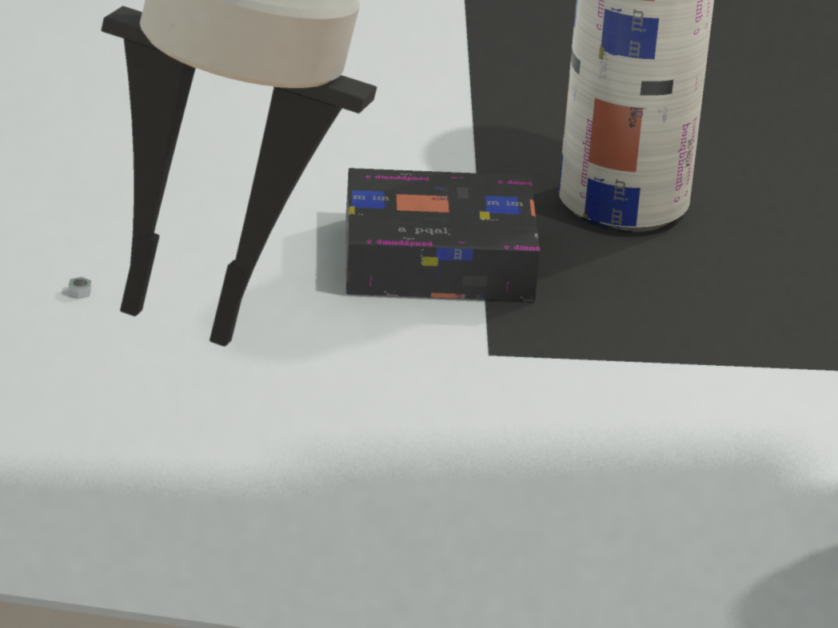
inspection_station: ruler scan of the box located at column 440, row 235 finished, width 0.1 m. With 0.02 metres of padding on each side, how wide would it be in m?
0.14 metres
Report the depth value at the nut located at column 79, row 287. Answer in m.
1.52 metres
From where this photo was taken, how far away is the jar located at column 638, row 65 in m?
1.55 metres
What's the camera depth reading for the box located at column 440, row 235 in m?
1.53 metres
